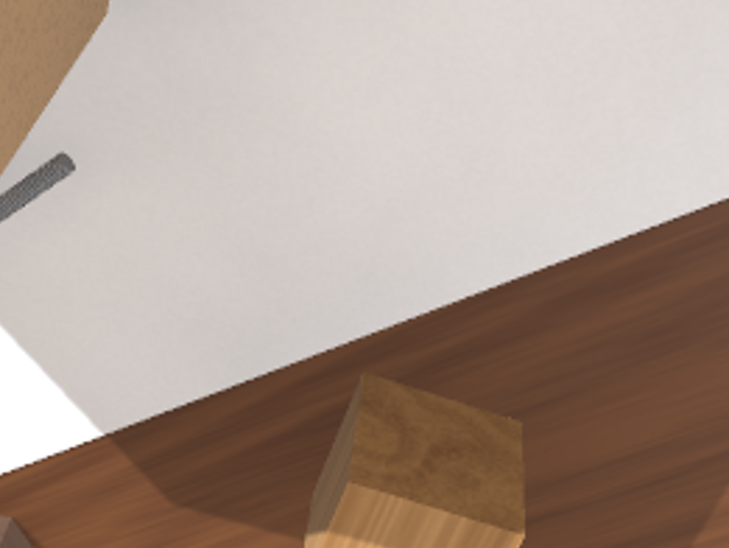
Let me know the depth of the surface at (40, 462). 20.5 cm
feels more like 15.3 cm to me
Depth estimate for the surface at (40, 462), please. 20.5 cm
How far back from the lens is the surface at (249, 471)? 20.3 cm
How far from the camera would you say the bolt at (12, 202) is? 17.7 cm
